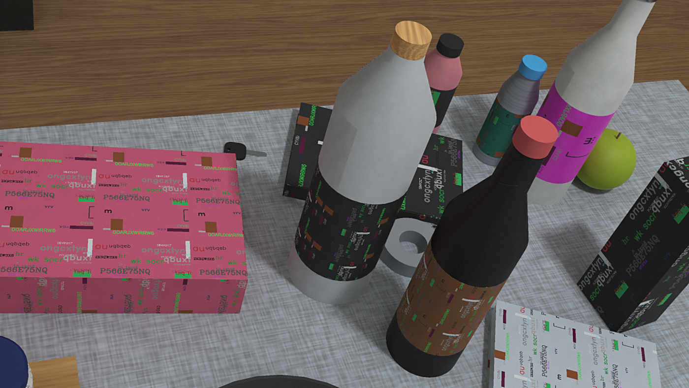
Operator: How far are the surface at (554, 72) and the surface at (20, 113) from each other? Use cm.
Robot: 144.3 cm
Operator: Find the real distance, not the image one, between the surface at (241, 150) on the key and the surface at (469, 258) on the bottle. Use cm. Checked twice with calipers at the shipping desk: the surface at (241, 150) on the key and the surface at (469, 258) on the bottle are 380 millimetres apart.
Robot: 38 cm
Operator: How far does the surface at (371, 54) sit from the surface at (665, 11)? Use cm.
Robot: 119.9 cm
